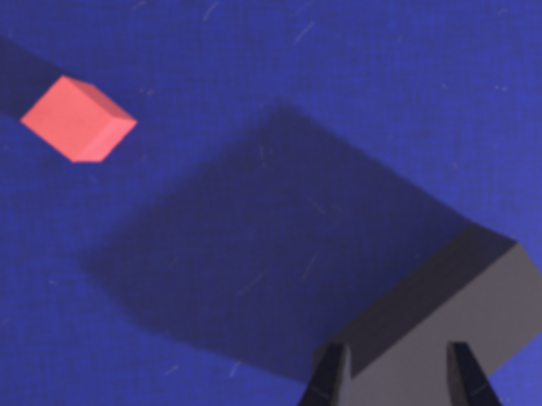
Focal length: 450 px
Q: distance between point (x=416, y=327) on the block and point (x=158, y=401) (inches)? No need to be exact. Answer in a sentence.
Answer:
A straight line from point (x=416, y=327) on the block to point (x=158, y=401) would be 6 inches long.
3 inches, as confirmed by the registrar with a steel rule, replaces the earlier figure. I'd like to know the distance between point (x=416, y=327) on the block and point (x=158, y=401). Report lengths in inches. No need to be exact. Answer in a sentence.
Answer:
Taking depth into account, point (x=416, y=327) on the block and point (x=158, y=401) are 3 inches apart.
